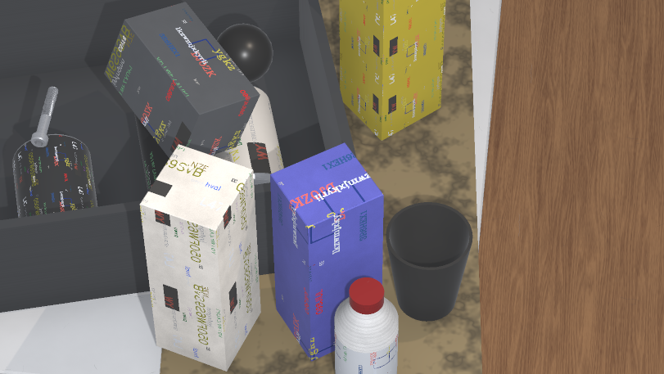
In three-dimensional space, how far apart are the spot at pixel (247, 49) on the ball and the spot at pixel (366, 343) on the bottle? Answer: 1.1 feet
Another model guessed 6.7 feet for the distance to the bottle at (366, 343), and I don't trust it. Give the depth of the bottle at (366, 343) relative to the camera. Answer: 6.1 feet
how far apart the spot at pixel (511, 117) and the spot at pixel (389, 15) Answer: 4.1 feet
